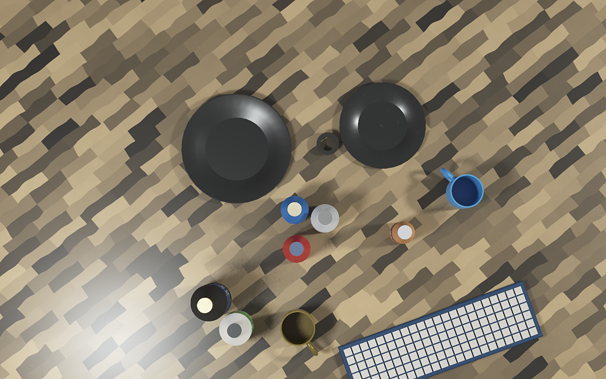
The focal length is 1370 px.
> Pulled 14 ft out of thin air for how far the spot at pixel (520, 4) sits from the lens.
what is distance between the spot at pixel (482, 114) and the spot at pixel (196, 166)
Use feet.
2.1
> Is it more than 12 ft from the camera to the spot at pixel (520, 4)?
no
